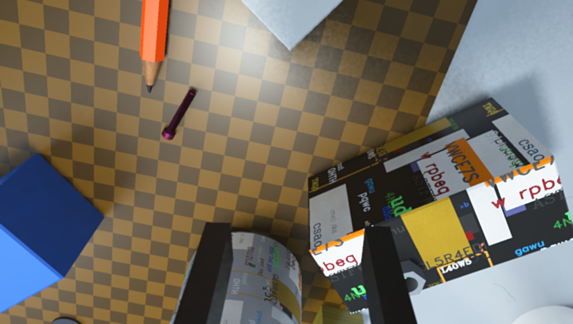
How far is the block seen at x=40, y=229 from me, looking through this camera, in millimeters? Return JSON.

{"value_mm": 200}

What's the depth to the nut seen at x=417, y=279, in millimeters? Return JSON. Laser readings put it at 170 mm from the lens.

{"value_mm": 170}

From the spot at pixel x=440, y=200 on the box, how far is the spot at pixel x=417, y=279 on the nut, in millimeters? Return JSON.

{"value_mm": 34}

